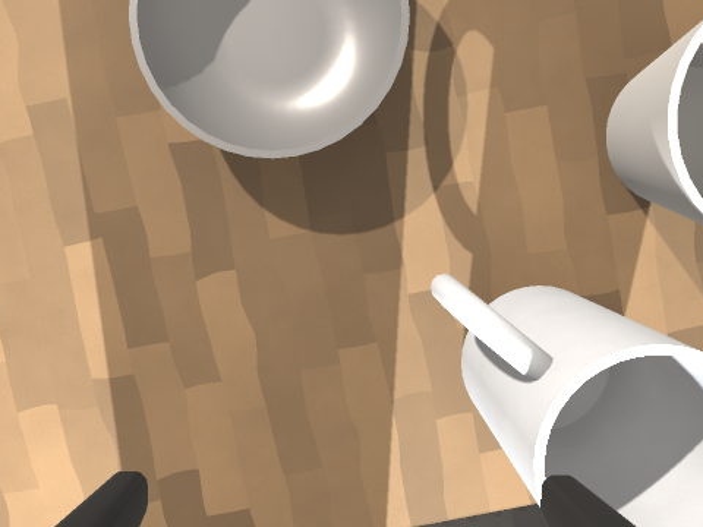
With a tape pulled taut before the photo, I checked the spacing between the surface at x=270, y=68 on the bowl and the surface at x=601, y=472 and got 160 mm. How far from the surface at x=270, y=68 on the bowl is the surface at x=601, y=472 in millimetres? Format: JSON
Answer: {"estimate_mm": 160}
